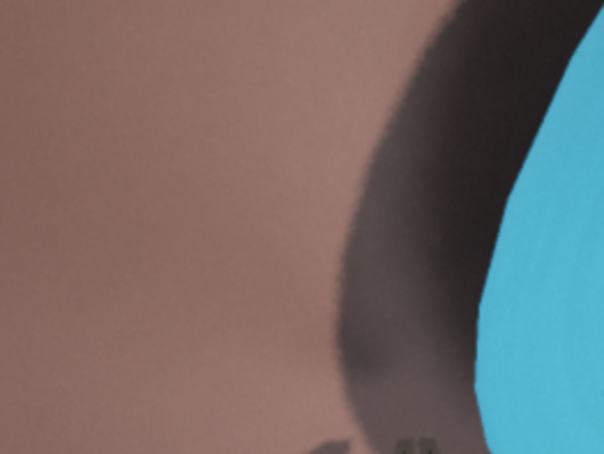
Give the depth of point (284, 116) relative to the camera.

Approx. 3.8 inches.

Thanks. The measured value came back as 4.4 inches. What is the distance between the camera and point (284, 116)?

4.4 inches.

